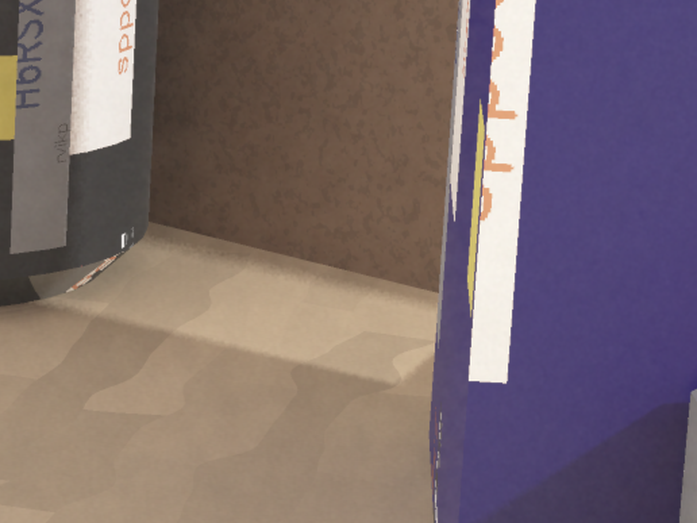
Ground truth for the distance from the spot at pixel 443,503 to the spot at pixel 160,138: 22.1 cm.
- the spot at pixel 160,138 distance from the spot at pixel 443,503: 22.1 cm
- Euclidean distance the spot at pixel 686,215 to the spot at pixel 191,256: 26.4 cm
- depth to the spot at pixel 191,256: 76 cm
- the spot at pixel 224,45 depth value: 76.4 cm
